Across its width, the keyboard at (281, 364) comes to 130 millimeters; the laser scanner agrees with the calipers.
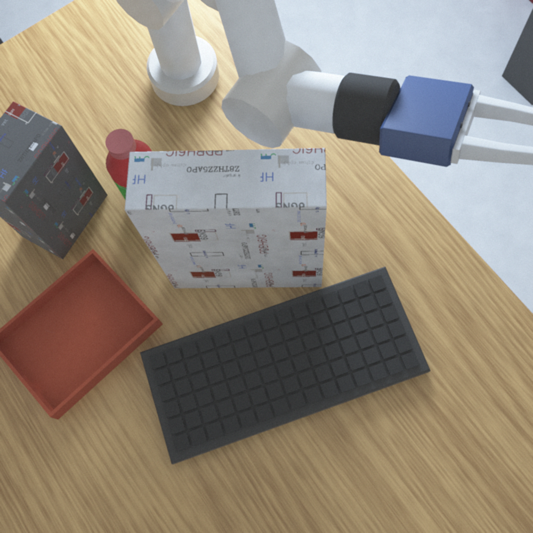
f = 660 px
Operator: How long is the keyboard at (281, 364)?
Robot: approx. 300 millimeters
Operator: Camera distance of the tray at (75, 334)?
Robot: approx. 782 millimeters
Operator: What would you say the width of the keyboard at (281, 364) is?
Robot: 130 millimeters
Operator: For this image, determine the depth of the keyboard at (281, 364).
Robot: approx. 742 millimeters
